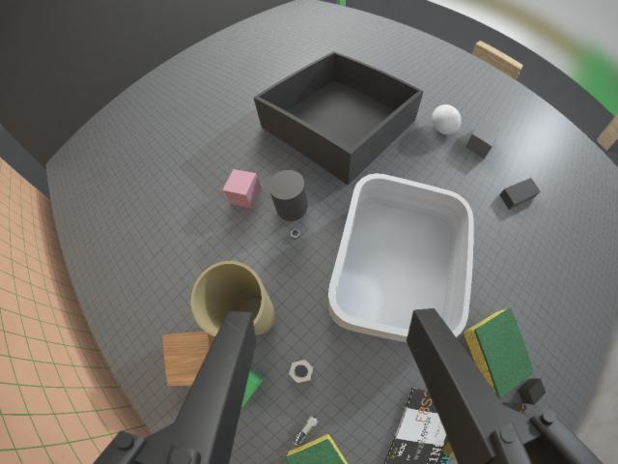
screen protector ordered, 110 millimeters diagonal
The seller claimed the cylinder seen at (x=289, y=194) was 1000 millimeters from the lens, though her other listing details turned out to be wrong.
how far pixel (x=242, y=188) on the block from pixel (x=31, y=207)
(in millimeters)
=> 699 millimeters.
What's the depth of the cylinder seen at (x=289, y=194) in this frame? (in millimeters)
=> 342 millimeters.
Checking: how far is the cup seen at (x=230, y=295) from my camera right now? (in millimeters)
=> 307 millimeters.
